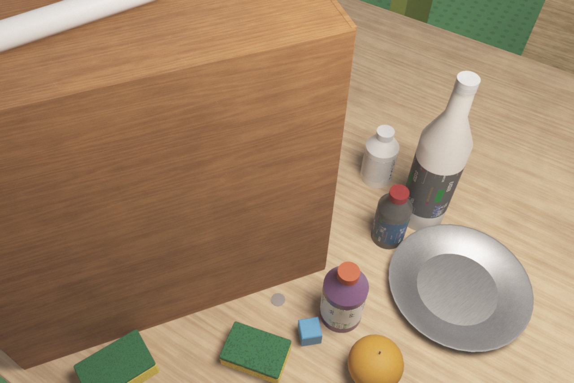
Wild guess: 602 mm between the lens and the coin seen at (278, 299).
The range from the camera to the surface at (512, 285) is 819 mm.
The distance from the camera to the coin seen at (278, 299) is 811 mm.
